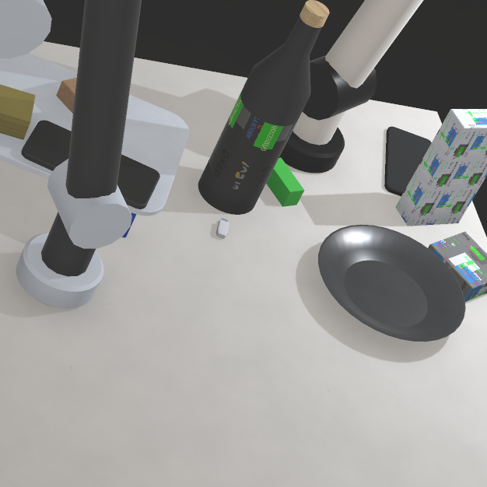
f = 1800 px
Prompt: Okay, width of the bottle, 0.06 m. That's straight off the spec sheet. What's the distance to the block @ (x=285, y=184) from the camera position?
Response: 1.85 m.

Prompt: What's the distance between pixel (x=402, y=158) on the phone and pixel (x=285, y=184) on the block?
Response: It comes to 0.19 m.

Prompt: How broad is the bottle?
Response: 0.06 m wide.

